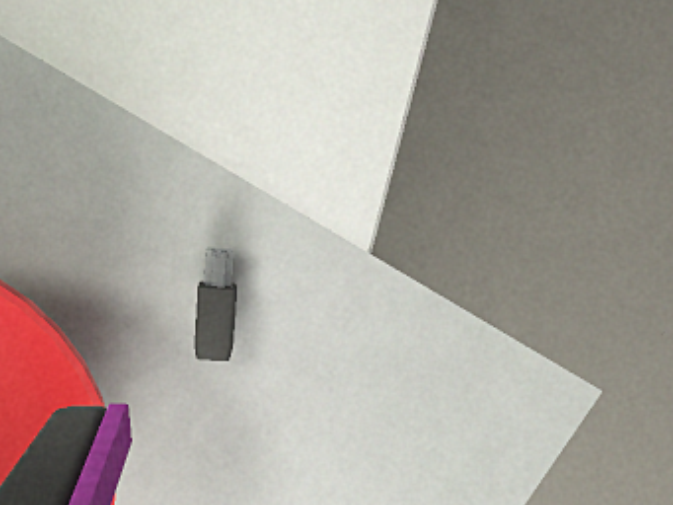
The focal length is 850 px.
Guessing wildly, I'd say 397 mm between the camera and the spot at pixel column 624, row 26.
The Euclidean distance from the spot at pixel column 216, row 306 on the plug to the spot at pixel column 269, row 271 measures 29 mm.
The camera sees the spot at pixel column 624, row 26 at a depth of 1084 mm.
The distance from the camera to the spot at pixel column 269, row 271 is 366 mm.
